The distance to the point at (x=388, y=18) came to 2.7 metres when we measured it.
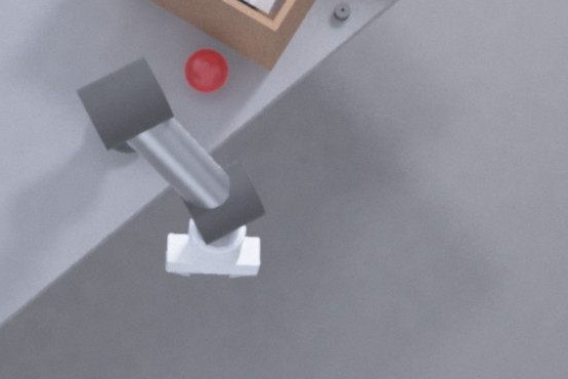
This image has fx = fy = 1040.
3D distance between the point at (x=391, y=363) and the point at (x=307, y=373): 0.2 metres.
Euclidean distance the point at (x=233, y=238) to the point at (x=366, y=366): 1.3 metres.
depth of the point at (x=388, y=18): 2.7 metres.
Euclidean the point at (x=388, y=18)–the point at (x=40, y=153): 1.3 metres.
